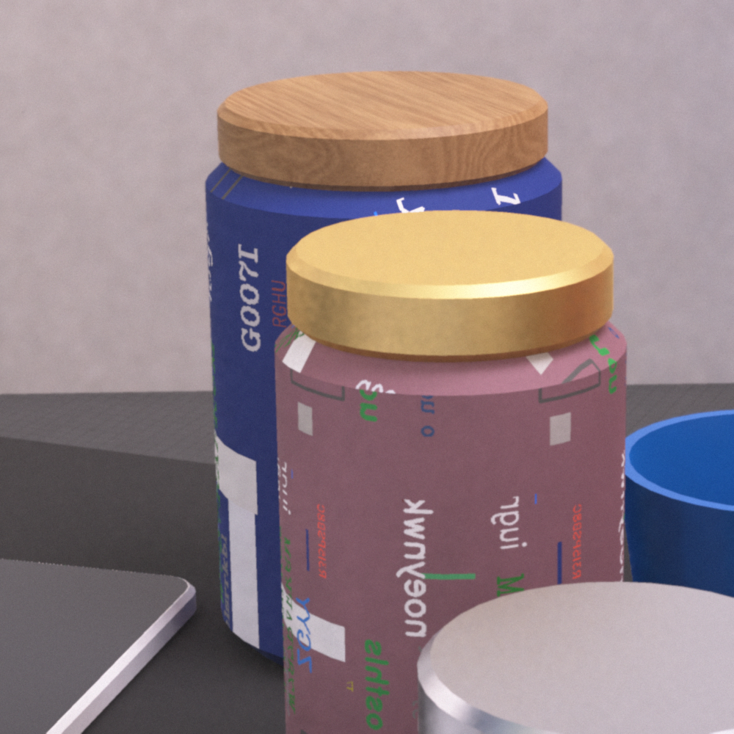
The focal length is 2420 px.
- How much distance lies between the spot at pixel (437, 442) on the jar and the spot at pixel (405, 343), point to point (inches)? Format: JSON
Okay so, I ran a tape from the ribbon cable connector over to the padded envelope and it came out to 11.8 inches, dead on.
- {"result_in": 0.8}
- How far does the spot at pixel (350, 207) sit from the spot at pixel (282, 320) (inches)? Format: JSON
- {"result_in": 1.3}
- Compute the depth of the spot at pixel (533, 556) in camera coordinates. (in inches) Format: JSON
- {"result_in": 18.3}
